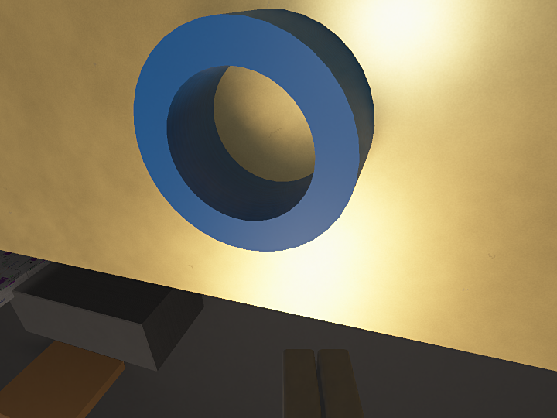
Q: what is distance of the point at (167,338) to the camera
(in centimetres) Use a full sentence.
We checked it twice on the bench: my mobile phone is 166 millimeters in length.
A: Measured from the camera, the point at (167,338) is 144.4cm away.
